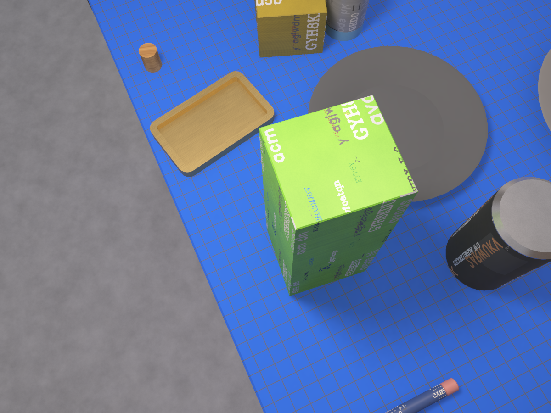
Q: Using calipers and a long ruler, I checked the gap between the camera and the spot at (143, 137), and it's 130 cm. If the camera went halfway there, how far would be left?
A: 65 cm
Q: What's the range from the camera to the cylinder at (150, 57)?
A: approximately 45.4 cm
